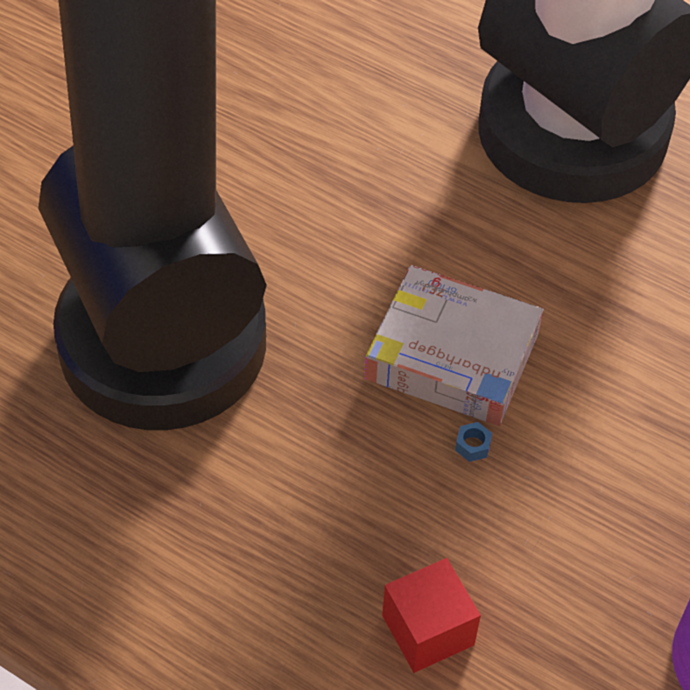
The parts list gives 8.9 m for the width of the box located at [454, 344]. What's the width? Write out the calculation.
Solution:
8.9 m can't be right, so I'll go by the picture.
Distance from the camera ≈ 95.1 cm
Endpoints: (384, 319), (523, 368)
Span in pixels = sqrt((523 - 384)^2 + (368 - 319)^2) = 147 px
Focal length ≈ 1590 px
True span = distance from the camera * span in pixels / focal length = 95.1 * 147 / 1590 = 8.8 cm
